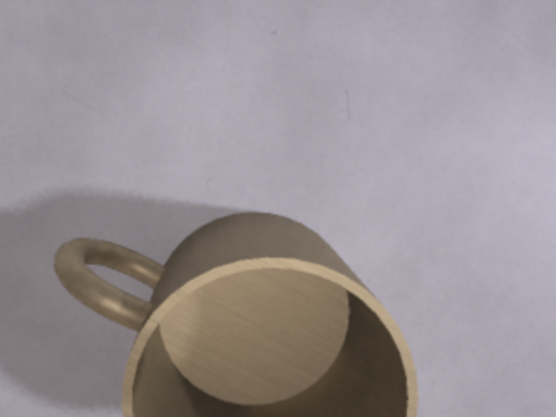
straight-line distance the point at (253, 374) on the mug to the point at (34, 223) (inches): 4.5
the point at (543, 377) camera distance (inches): 12.3
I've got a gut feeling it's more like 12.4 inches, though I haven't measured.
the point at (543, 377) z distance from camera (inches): 12.3
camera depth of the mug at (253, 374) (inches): 11.6
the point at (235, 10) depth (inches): 11
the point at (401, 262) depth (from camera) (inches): 11.8
